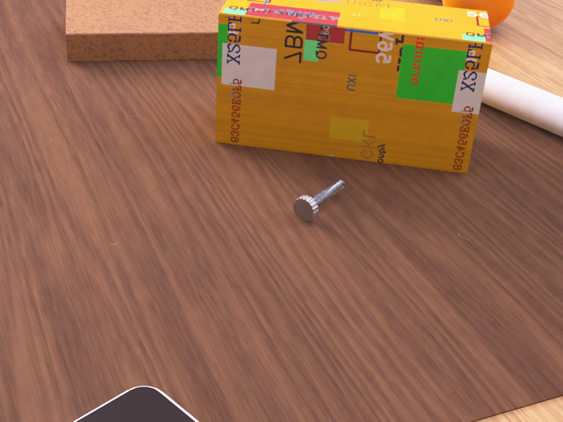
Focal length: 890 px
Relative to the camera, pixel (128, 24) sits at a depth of 27.2 inches.
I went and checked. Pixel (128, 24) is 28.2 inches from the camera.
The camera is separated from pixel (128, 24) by 28.2 inches.
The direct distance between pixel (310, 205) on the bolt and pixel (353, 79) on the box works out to 3.8 inches.
